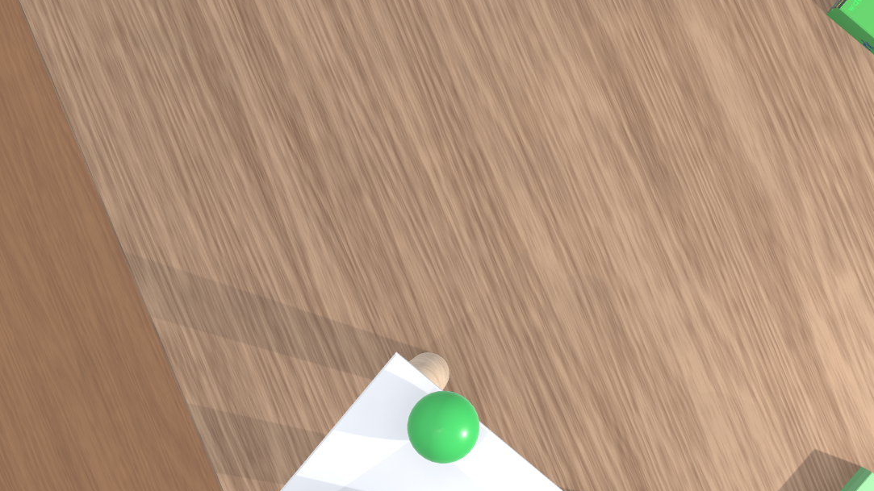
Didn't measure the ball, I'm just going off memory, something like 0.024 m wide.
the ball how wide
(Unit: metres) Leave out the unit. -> 0.036
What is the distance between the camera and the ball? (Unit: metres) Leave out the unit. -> 0.935
